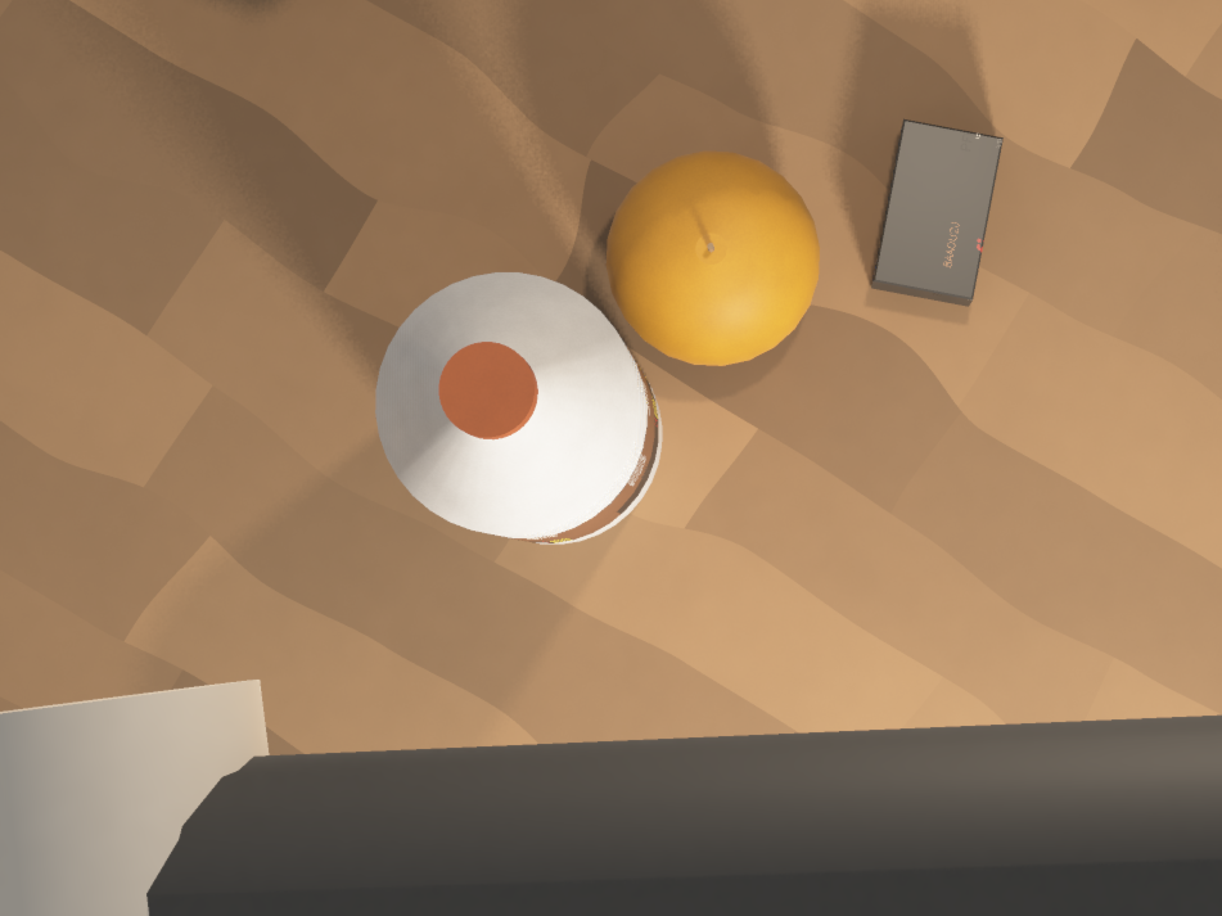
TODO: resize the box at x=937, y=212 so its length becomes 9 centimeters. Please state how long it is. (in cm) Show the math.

Depth ≈ 137.3 cm
Opposite edges: (921, 297), (953, 128)
Apparent size = √((953 − 921)² + (297 − 128)²) = 172 px
Focal length ≈ 3500 px
Physical size = depth × apparent size / focal length = 137.3 × 172 / 3500 = 6.7 cm
